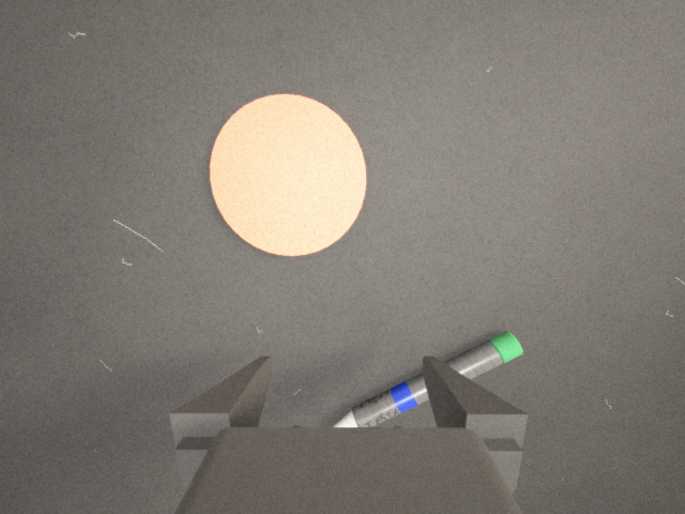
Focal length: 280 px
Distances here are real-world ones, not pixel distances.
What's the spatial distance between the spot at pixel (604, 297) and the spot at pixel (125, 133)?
Just about 30.1 centimetres.
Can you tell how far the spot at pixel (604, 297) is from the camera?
I'd estimate 18 centimetres.
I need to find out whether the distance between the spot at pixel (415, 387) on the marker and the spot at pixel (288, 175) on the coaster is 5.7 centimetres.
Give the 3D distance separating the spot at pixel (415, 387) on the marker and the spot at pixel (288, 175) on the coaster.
They're about 15.1 centimetres apart.
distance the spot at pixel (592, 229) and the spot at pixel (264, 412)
My estimate is 24.2 centimetres.
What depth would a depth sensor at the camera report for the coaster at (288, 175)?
I'd estimate 15.3 centimetres.
